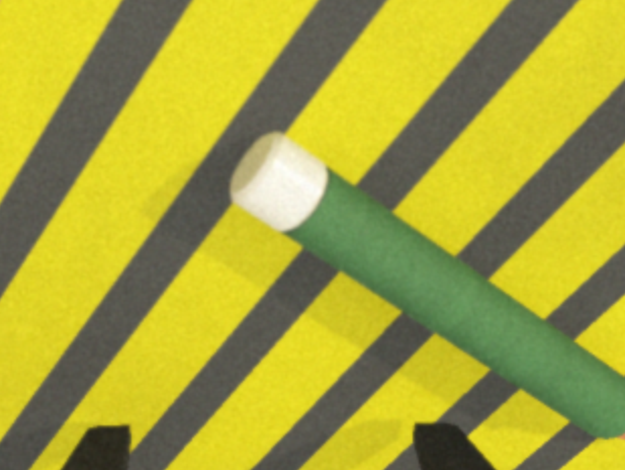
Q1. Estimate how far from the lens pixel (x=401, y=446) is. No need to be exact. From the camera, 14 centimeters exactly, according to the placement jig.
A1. 14 centimeters

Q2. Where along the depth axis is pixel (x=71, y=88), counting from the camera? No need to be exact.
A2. 9 centimeters

